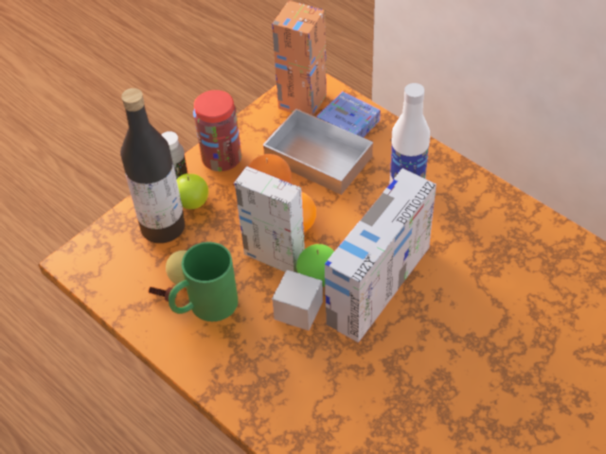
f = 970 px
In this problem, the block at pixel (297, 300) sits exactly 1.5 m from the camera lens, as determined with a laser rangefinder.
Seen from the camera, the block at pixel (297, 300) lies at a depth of 1.5 m.
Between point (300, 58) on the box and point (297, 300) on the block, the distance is 0.5 m.
